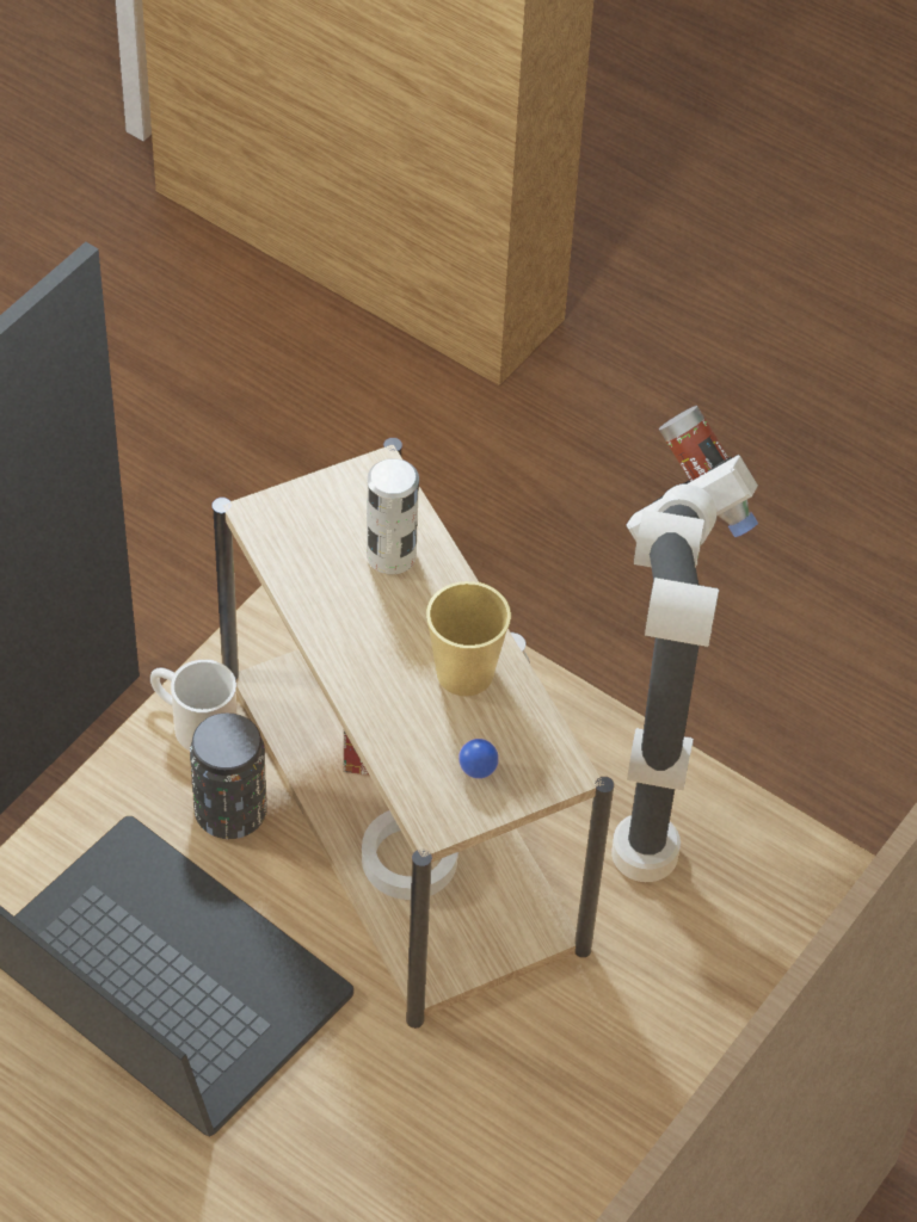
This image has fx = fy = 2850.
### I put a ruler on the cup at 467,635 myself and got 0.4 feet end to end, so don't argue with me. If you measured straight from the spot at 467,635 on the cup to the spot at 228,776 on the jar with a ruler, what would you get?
1.2 feet.

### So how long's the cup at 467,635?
0.4 feet.

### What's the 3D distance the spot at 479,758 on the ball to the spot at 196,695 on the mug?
1.9 feet.

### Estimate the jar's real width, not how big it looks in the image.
0.3 feet.

